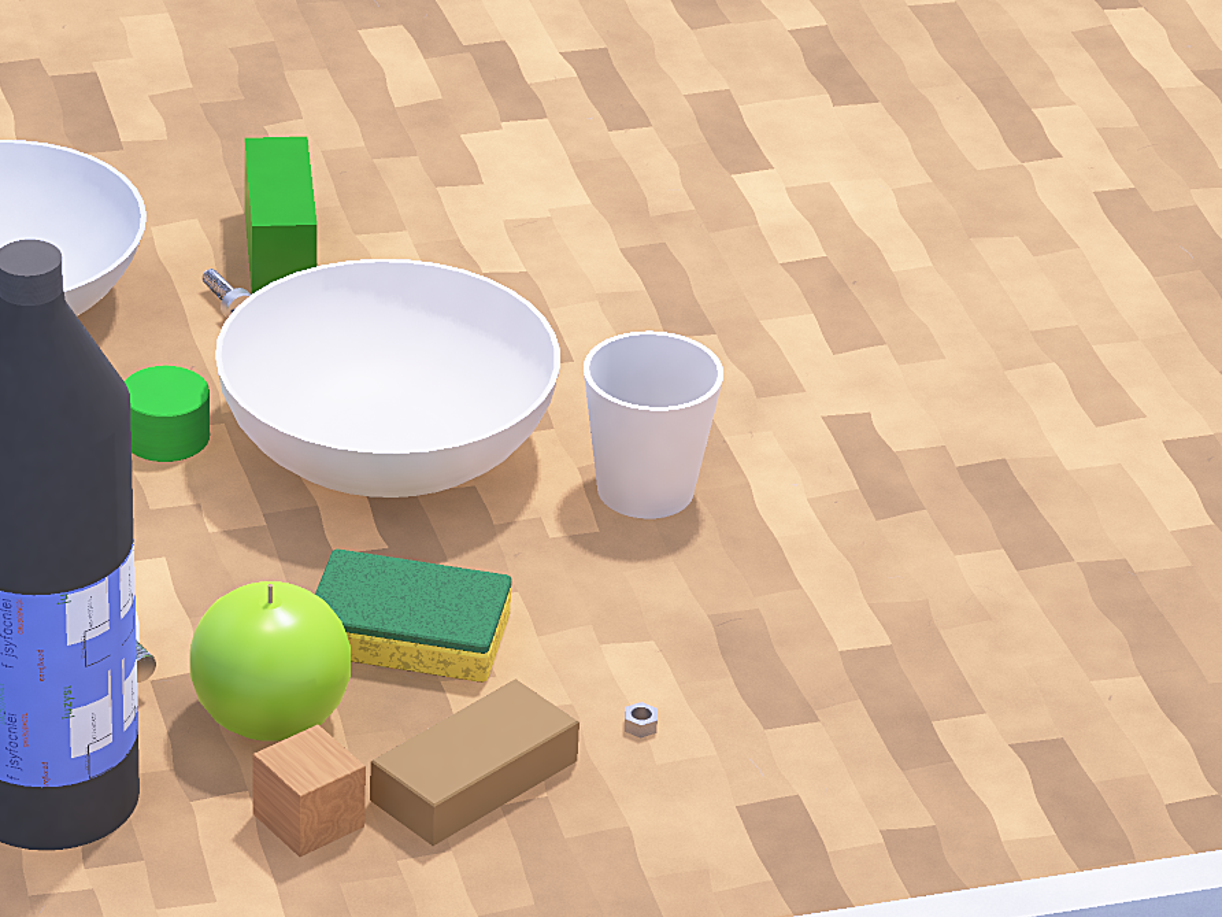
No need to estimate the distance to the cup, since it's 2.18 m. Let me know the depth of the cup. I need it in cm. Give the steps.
Depth ≈ 218.0 cm (given)
There's nothing to calculate: the depth is 218.0 cm.
